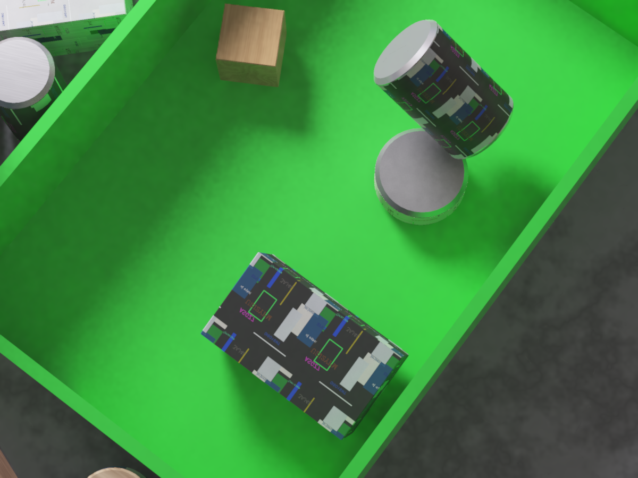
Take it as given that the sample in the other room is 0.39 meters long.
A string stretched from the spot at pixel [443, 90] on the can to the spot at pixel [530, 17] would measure 0.2 meters.
